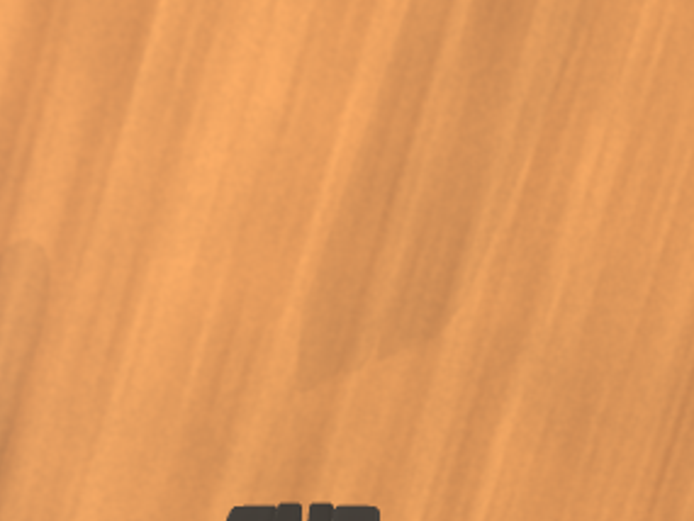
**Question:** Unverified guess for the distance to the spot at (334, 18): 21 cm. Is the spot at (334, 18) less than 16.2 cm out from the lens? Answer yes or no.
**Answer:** Yes.

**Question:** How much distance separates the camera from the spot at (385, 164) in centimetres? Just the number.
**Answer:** 11.5

